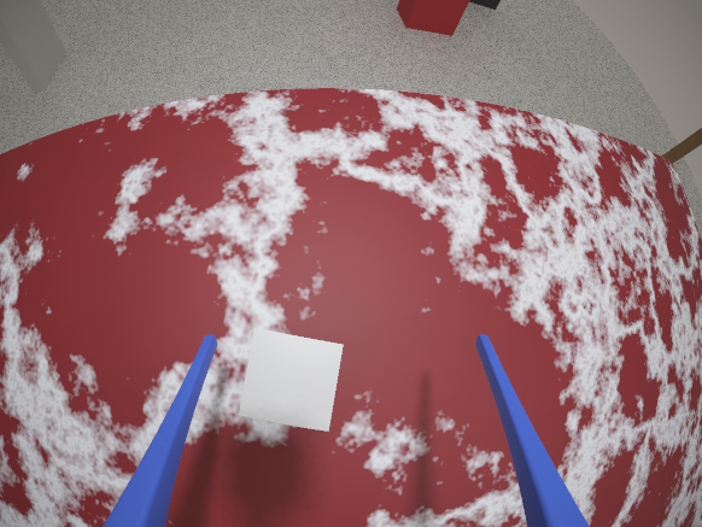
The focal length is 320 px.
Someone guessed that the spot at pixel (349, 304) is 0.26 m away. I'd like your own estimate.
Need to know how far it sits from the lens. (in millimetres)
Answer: about 179 millimeters
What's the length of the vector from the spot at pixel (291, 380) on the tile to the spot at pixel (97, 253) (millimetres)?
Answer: about 149 millimeters
